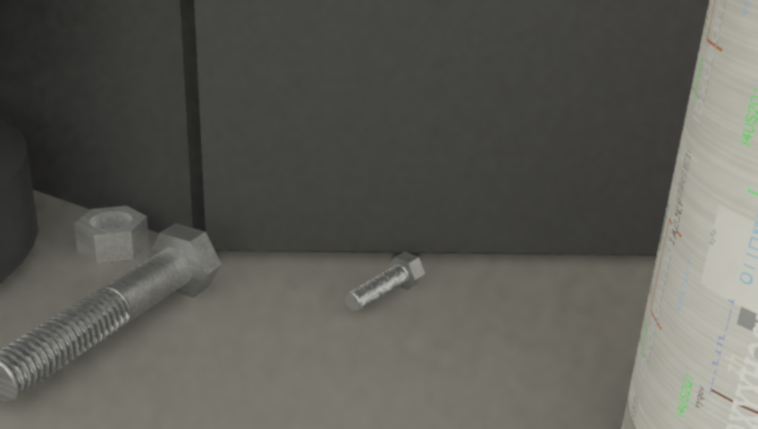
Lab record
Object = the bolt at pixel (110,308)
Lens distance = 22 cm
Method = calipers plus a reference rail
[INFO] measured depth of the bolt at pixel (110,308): 22 cm
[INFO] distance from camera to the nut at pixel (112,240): 26 cm
